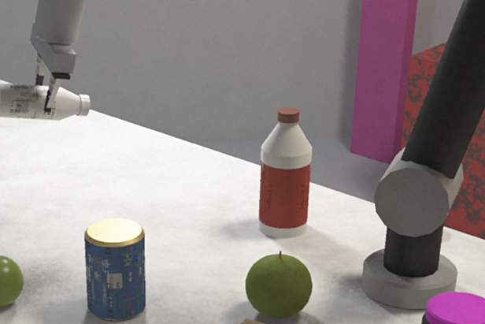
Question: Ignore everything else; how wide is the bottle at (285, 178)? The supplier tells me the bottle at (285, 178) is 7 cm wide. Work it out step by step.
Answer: Physical span ≈ 7.0 cm (your figure)
No estimate is needed, so the answer is 7.0 cm.
